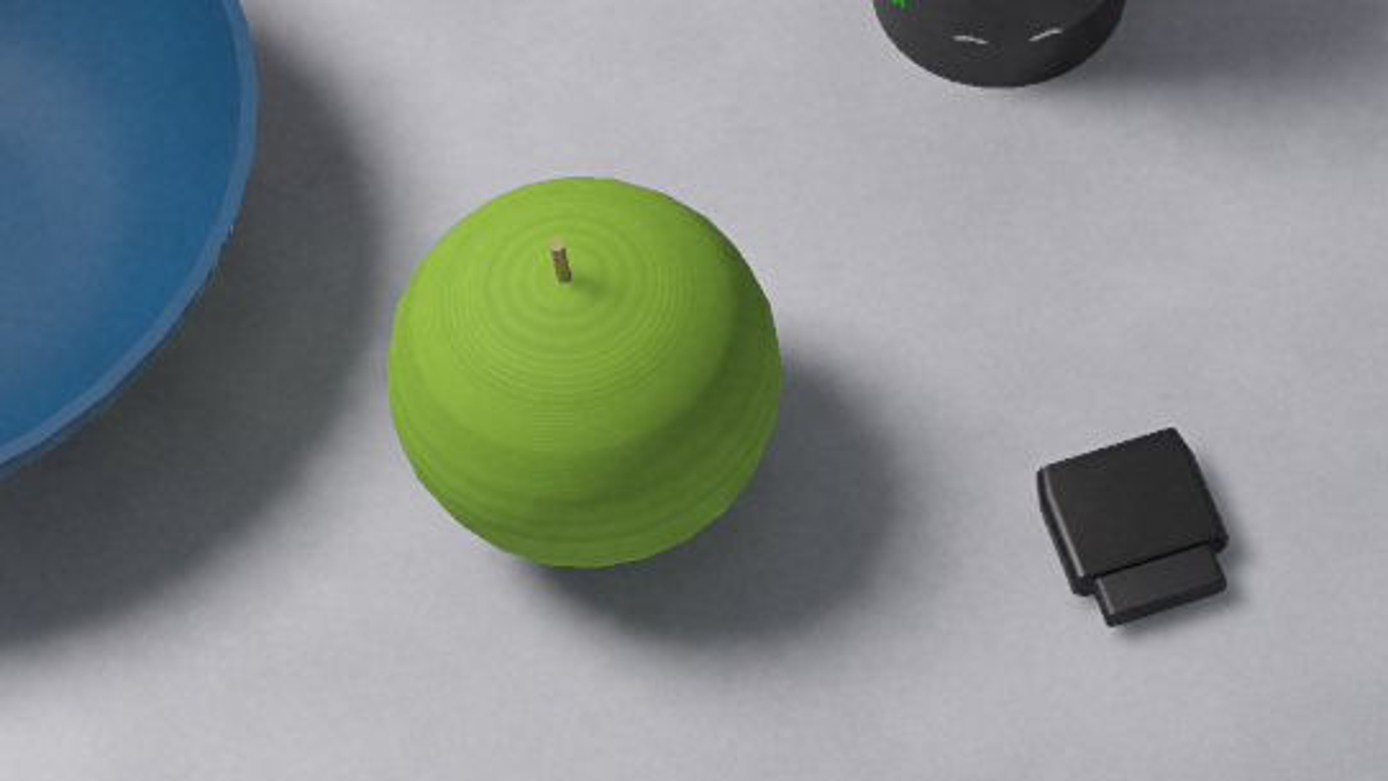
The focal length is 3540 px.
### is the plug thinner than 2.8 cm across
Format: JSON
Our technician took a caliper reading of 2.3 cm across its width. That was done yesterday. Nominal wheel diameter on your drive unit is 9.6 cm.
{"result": true}

